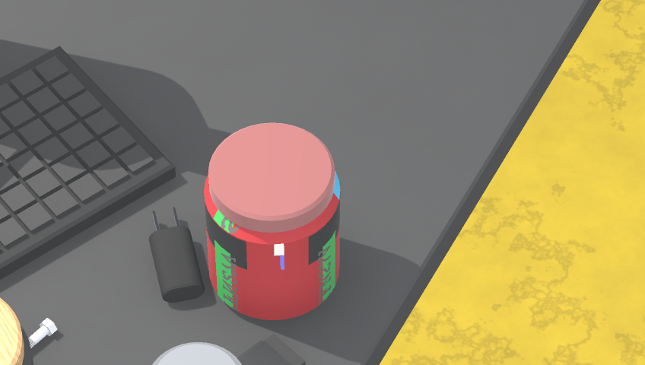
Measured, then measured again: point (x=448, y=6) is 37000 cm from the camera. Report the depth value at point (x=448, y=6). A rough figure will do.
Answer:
It looks closer to 157 cm, so I'd double-check that 37000 cm.
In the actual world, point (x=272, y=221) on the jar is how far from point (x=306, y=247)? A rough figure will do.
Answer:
They're about 3 cm apart.
